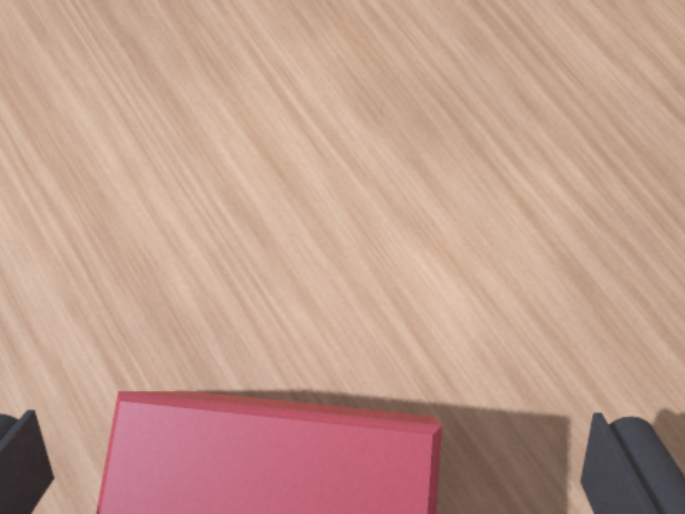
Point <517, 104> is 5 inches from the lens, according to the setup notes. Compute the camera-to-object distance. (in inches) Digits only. 5
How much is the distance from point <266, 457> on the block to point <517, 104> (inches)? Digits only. 4
